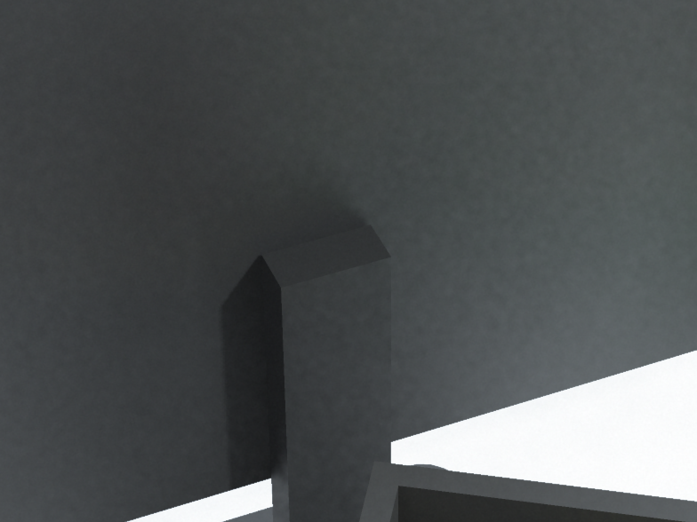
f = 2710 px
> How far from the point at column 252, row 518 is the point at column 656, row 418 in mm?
about 248 millimetres
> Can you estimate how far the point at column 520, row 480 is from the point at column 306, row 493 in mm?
about 146 millimetres
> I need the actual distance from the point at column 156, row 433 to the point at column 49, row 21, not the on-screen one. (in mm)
about 258 millimetres
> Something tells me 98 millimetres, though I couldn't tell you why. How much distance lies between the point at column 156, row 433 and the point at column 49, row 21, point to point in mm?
about 258 millimetres
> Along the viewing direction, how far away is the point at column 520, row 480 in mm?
about 1232 millimetres
